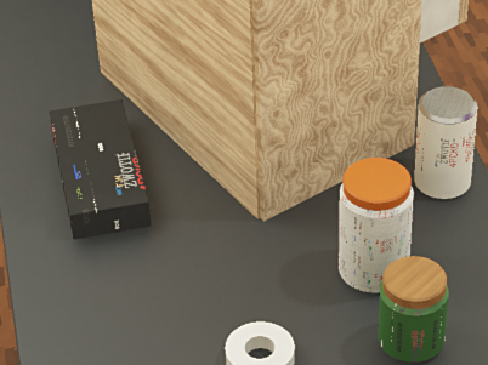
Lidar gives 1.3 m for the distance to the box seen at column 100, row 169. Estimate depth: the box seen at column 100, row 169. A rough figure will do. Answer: 1.3 m
